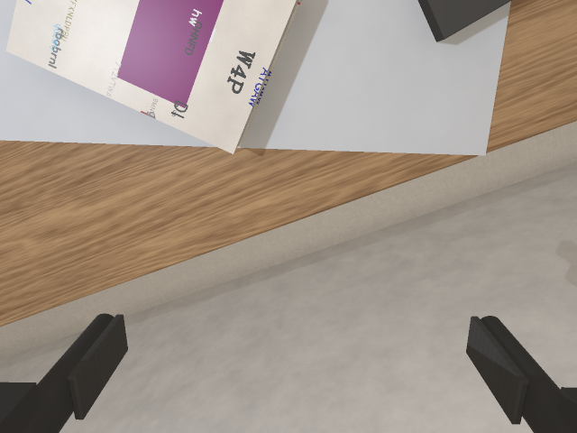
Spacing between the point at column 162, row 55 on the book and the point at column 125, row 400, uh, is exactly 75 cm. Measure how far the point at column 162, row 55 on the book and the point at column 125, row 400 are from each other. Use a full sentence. The direct distance between the point at column 162, row 55 on the book and the point at column 125, row 400 works out to 75 cm.
